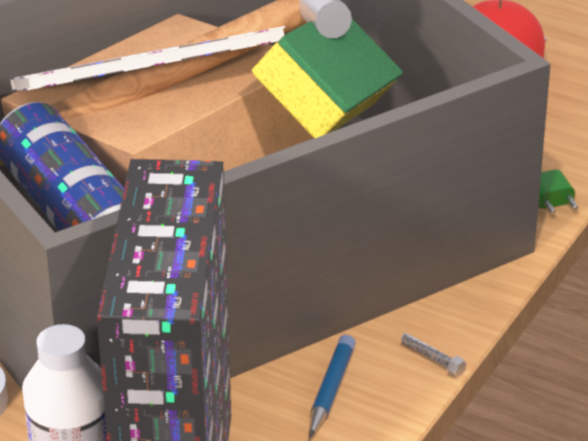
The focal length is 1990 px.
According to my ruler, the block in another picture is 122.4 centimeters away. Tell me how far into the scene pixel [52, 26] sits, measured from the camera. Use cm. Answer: Approximately 152.8 centimeters
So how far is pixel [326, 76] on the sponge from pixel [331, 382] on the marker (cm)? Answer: Approximately 21.3 centimeters
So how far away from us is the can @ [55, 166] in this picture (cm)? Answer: Approximately 135.7 centimeters
